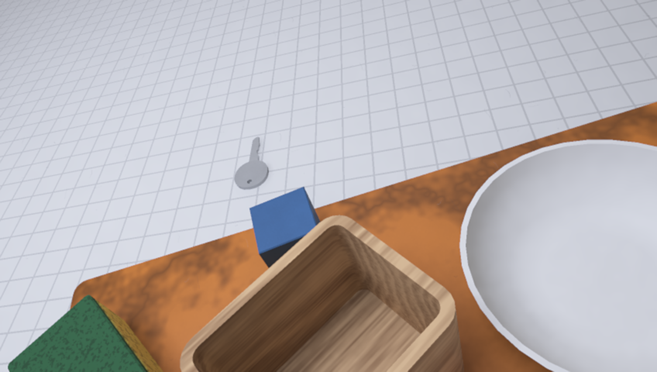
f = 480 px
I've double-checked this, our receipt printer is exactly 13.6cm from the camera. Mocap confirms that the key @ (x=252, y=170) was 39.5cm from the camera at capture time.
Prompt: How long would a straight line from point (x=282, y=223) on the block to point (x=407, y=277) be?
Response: about 10.7cm

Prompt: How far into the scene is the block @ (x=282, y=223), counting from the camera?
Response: about 30.1cm

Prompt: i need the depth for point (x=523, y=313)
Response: about 25.6cm

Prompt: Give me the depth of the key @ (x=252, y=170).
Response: 39.5cm

